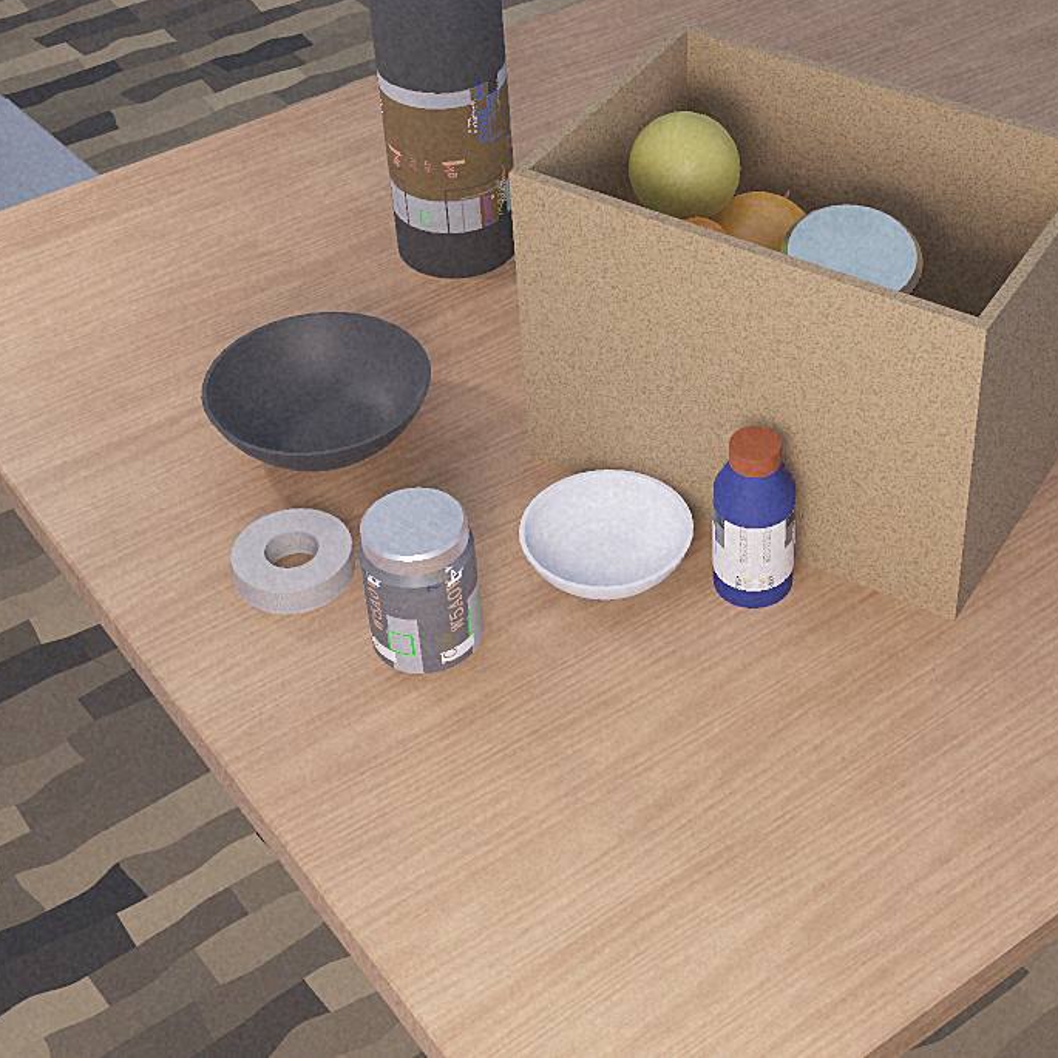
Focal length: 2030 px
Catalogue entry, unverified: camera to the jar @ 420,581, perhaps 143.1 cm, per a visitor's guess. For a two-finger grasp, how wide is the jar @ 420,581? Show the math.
Distance ≈ 112.5 cm
Endpoints: (365, 588), (477, 572)
Size in pixels = √((477 - 365)² + (588 - 572)²) = 113 px
Physical size = distance × size in pixels / focal length = 112.5 × 113 / 2030 = 6.3 cm
